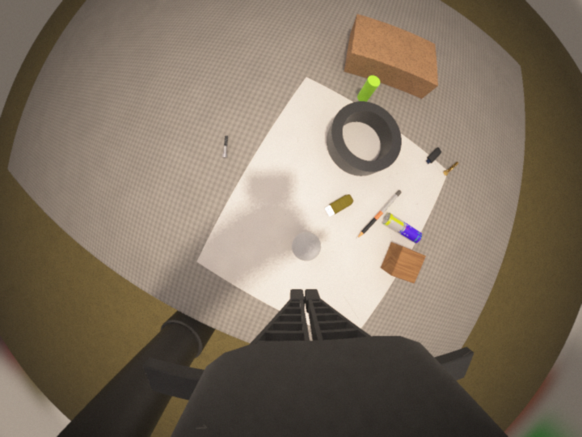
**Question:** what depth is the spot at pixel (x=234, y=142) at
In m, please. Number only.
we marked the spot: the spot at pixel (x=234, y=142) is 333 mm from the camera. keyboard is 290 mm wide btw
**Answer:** 0.333

